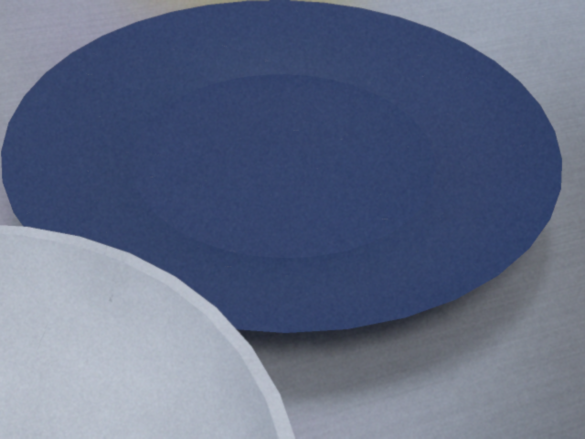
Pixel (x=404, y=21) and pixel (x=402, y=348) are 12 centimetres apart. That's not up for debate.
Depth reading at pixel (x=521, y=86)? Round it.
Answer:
24 centimetres
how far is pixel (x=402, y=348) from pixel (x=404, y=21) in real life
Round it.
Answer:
12 centimetres
